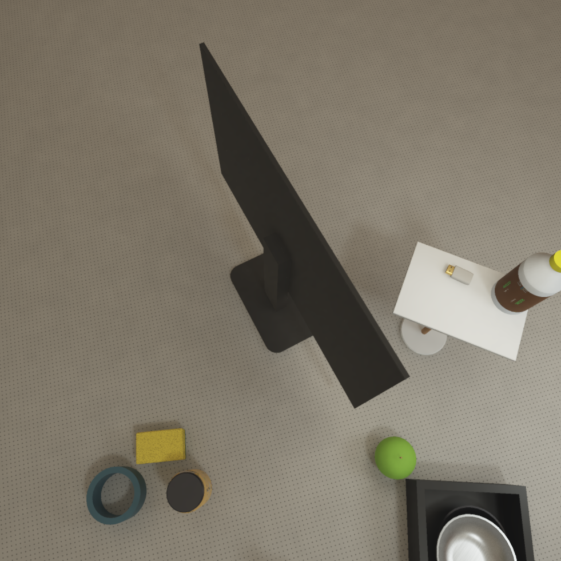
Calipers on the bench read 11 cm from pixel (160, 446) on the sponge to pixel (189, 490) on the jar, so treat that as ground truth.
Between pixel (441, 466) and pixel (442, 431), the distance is 6 cm.
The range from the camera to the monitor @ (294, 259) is 69.3 cm.
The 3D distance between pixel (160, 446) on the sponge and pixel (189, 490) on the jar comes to 11 cm.
